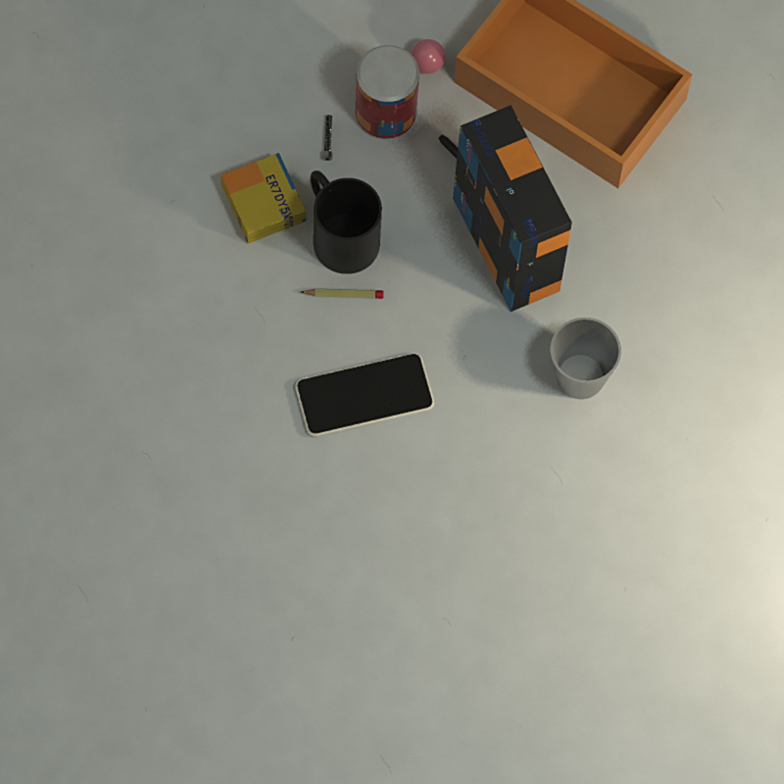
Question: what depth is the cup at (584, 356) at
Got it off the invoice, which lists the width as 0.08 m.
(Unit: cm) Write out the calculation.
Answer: Physical size ~ 8.0 cm (your figure)
Edge pixels: (552, 358), (619, 358)
Size in the image = 619 - 552 = 67 px
Focal length ~ 3580 px
Distance from the camera = focal length * physical size / size in the image = 3580 * 8.0 / 67 = 427.5 cm
